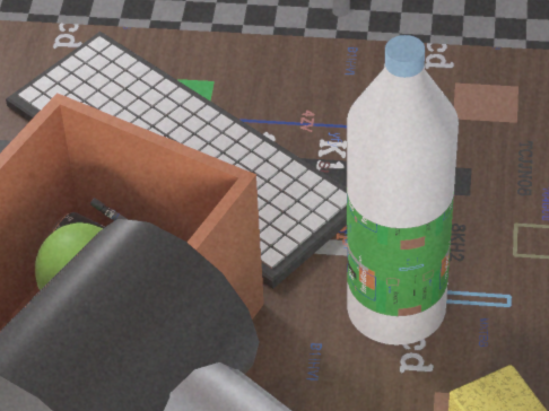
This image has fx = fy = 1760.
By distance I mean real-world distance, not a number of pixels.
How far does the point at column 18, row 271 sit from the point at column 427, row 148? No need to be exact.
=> Roughly 0.4 meters.
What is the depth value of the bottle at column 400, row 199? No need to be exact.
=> Roughly 1.4 meters.
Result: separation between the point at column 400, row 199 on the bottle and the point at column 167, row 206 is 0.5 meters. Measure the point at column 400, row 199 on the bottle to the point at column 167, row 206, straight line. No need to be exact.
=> 0.5 meters.
